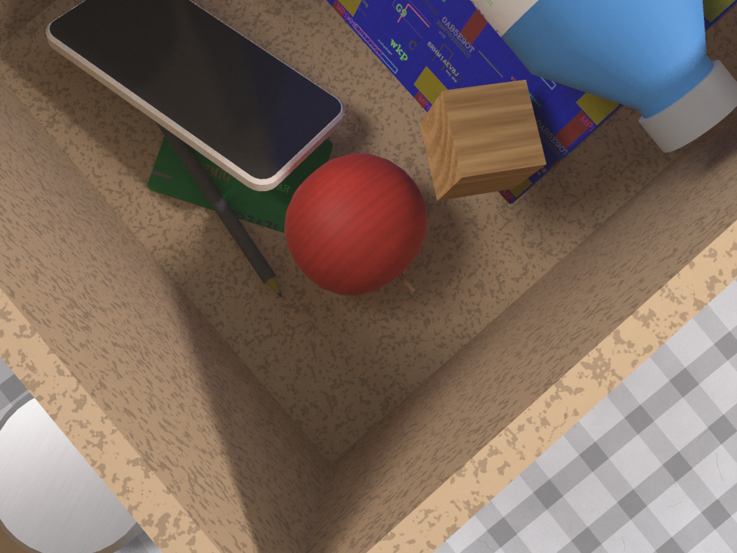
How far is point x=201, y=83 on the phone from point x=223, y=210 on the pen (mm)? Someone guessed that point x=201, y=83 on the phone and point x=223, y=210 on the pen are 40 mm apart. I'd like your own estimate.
63
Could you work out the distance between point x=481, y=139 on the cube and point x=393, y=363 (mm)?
136
